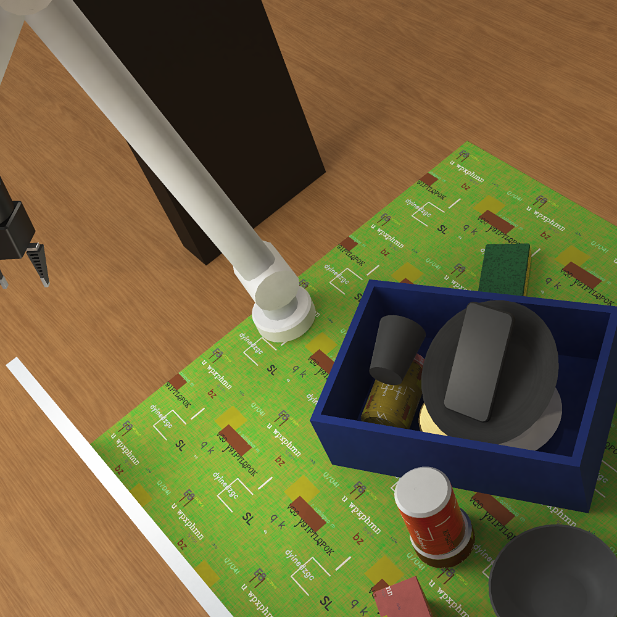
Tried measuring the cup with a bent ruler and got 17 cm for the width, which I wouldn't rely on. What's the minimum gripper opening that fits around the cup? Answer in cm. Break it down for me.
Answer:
Distance ~ 162.0 cm
Edges: (375, 340), (413, 359)
Size in the image = sqrt((413 - 375)**2 + (359 - 340)**2) = 42 px
Focal length ~ 1130 px
True size = distance * size in the image / focal length = 162.0 * 42 / 1130 = 6.0 cm
